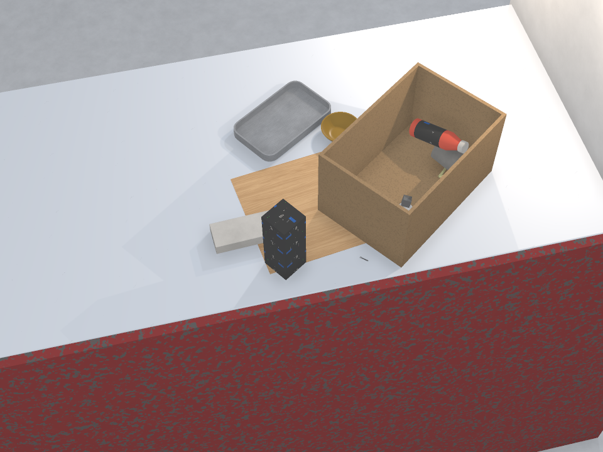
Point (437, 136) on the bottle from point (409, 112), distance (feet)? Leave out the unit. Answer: 0.5
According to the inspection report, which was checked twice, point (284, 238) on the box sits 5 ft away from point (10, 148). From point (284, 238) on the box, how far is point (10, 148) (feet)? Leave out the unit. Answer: 5
